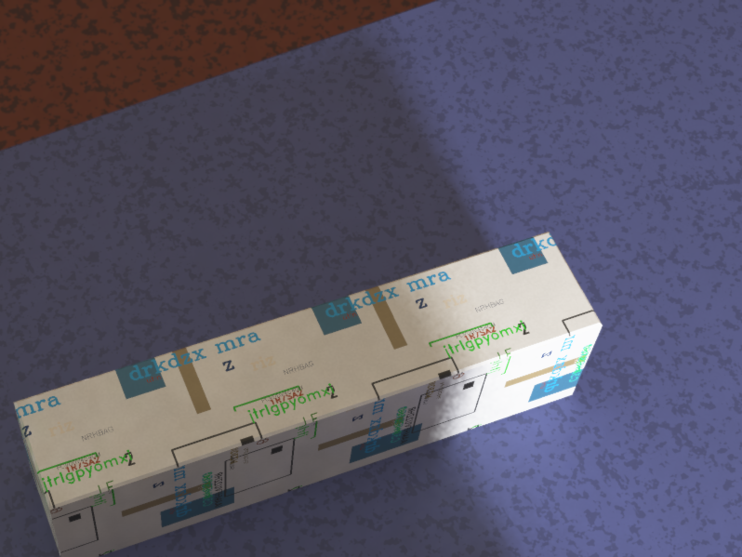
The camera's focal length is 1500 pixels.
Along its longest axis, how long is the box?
Around 181 mm.
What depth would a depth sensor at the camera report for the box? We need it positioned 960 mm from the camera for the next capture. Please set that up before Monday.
Around 456 mm.
